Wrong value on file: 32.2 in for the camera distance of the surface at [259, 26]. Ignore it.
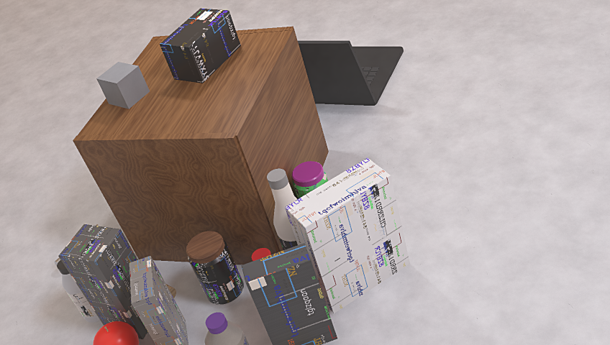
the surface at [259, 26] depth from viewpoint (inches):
79.5
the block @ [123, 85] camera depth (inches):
48.8
